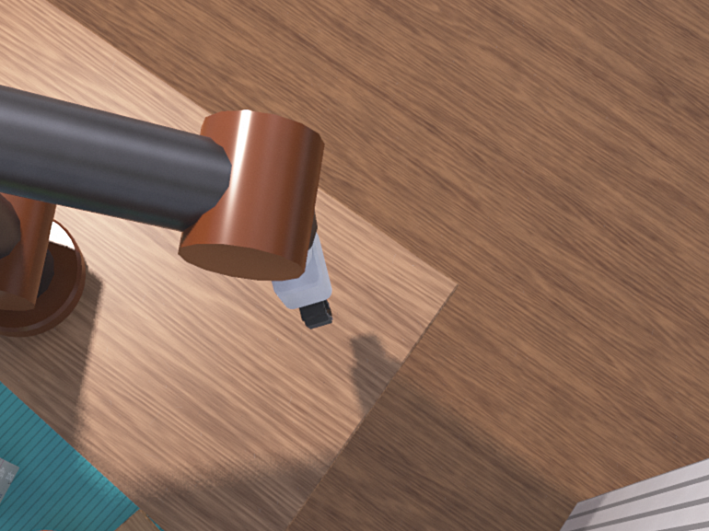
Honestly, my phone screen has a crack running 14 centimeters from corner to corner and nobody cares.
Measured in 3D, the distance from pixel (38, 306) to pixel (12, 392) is 10 centimeters.
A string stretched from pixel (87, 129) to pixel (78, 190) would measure 5 centimeters.
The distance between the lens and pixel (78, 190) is 95 centimeters.
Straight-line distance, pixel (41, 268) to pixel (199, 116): 30 centimeters.
